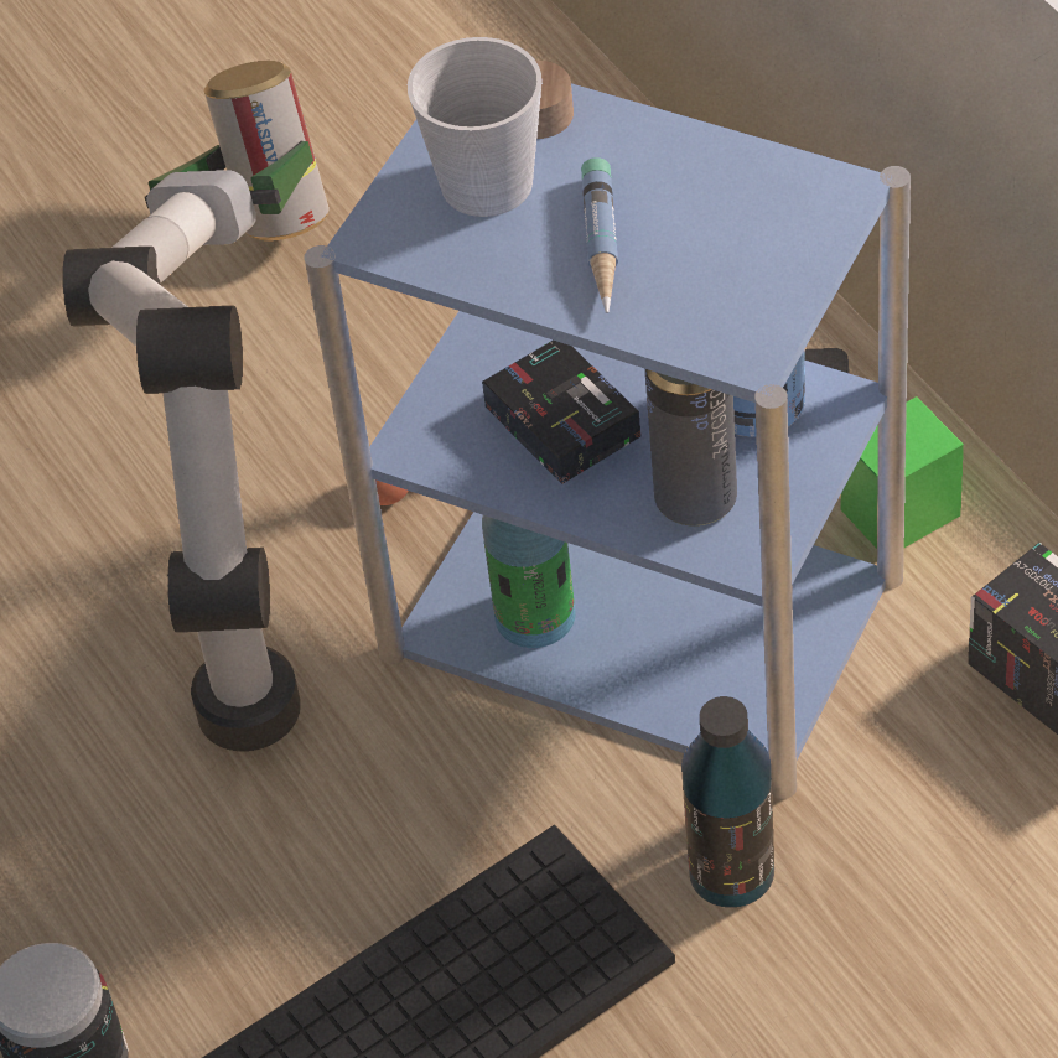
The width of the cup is 0.07 m.
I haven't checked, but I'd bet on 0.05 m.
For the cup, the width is 0.07 m.
